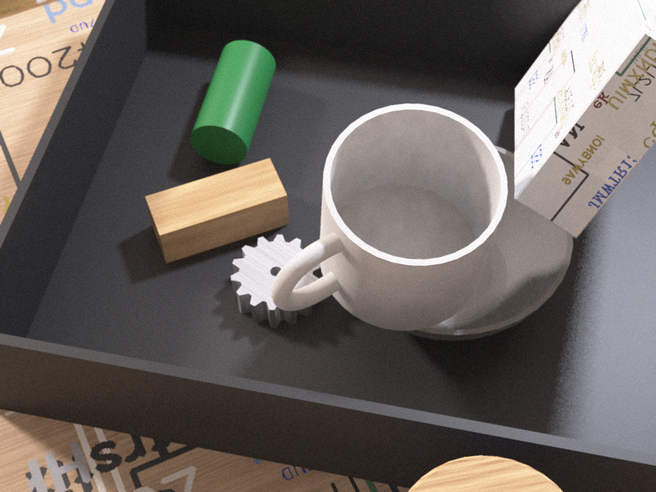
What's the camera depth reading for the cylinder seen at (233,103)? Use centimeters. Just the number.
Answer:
71
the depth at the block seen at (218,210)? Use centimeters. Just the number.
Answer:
67
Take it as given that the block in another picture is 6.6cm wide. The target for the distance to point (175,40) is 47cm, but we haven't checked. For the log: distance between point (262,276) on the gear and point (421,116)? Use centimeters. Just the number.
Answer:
14
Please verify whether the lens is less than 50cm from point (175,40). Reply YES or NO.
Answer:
NO
